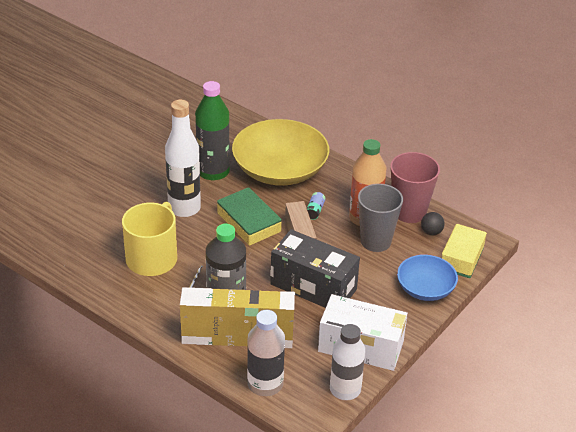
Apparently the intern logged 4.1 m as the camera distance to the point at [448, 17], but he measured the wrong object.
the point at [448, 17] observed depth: 3.9 m
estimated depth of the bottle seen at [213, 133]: 2.1 m
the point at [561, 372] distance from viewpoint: 2.7 m
